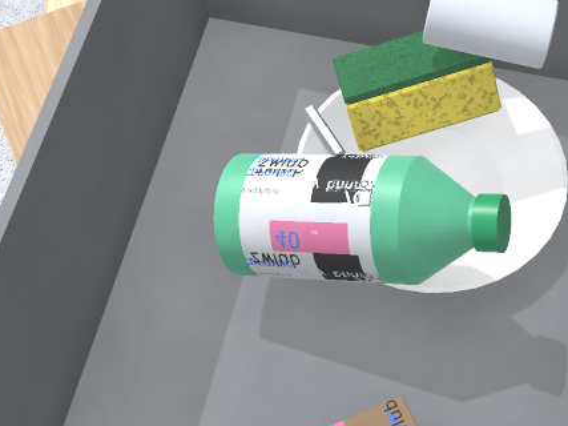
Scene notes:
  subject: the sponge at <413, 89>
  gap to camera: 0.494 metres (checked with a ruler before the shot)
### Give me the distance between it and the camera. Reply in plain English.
The depth is 0.494 metres.

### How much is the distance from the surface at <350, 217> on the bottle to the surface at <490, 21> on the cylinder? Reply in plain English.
Straight line: 0.099 metres.

